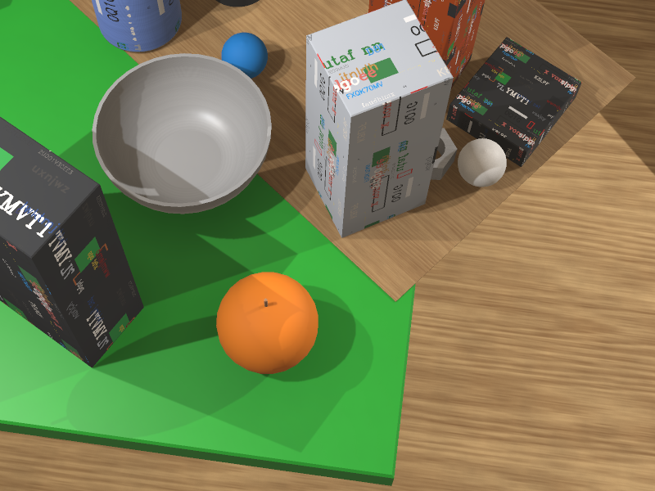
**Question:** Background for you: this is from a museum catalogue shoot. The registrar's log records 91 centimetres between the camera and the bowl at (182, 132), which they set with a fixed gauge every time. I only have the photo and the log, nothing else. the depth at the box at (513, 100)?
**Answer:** 90.5 centimetres

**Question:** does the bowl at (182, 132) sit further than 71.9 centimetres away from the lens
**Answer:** yes

